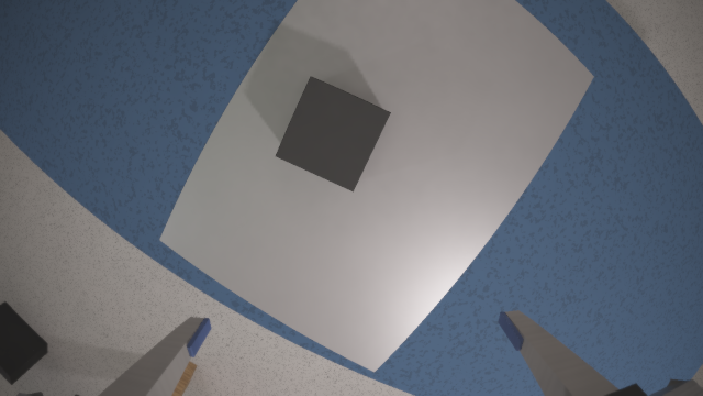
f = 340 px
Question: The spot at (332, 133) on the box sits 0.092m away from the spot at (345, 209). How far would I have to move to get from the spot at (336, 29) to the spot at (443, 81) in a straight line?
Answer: approximately 0.115m

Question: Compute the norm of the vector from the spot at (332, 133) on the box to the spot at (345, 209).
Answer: 0.092m

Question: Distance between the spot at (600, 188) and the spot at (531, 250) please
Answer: approximately 0.117m

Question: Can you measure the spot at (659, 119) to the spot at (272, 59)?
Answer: approximately 0.482m

